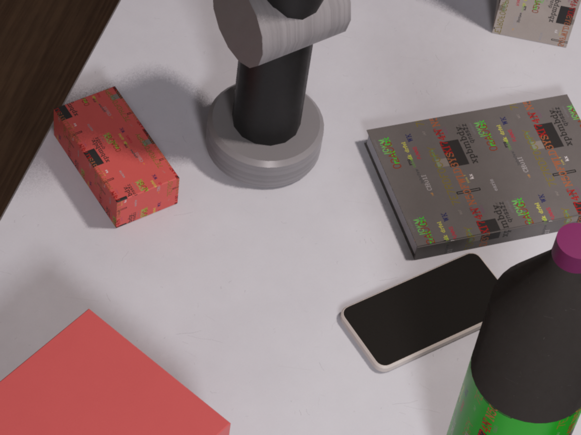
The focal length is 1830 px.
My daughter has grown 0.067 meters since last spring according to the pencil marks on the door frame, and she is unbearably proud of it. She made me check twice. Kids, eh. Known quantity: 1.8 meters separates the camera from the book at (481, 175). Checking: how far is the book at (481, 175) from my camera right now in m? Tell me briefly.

The book at (481, 175) sits 1.8 meters from the camera.

